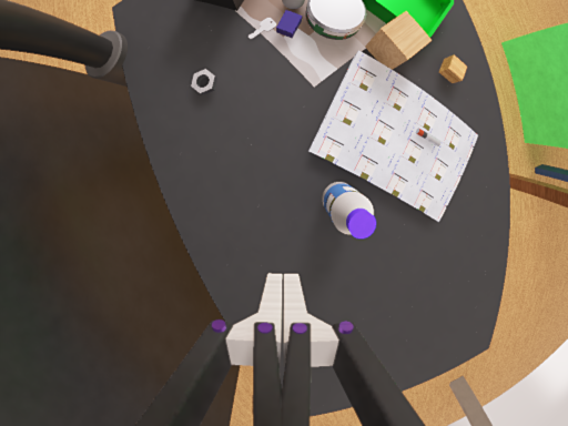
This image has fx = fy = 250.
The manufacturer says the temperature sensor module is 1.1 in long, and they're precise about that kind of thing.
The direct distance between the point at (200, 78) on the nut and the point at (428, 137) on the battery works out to 13.5 in.
